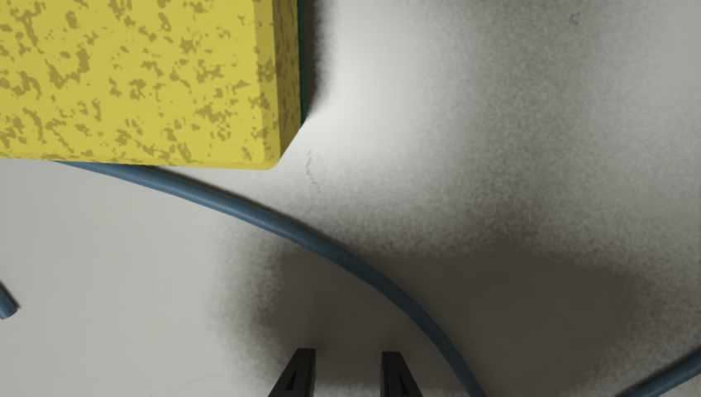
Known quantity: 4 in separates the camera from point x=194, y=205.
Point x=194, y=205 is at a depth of 4 in.
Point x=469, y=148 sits 3.5 in from the camera.
